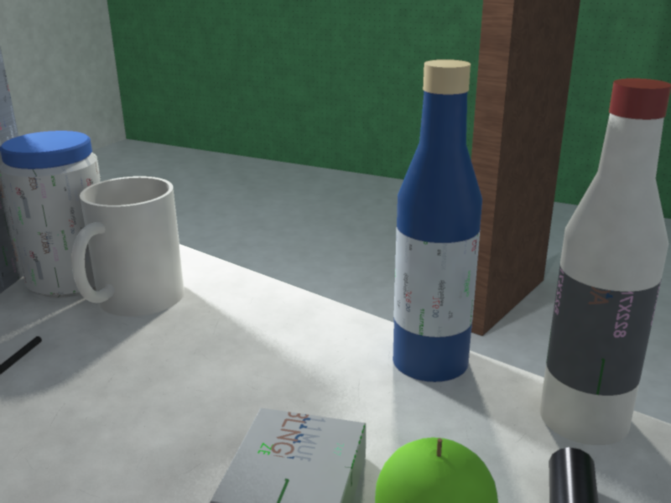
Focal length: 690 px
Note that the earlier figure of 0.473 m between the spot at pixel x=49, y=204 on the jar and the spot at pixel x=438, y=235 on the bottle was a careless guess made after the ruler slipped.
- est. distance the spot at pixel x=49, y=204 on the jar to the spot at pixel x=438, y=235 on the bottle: 0.351 m
